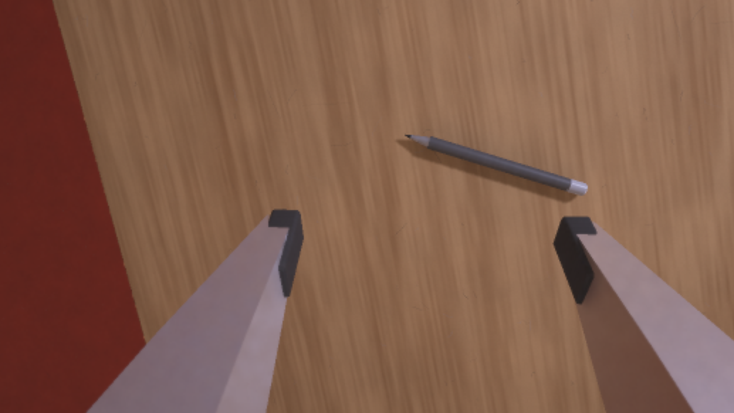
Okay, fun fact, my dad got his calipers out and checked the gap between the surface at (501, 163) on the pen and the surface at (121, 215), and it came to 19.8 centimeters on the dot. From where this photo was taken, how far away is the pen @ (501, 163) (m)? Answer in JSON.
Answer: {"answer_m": 0.208}
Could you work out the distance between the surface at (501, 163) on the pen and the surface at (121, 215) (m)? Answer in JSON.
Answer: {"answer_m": 0.198}
